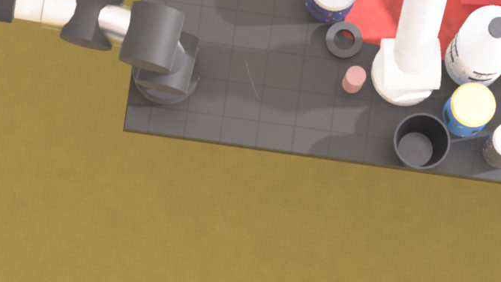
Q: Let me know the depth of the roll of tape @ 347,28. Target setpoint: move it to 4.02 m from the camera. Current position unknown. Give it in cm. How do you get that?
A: True span ≈ 5.6 cm
Endpoints: (325, 40), (361, 40)
Span in pixels = 361 - 325 = 36 px
Focal length ≈ 3100 px
Depth = focal length * true span / span in pixels = 3100 * 5.6 / 36 = 482.2 cm
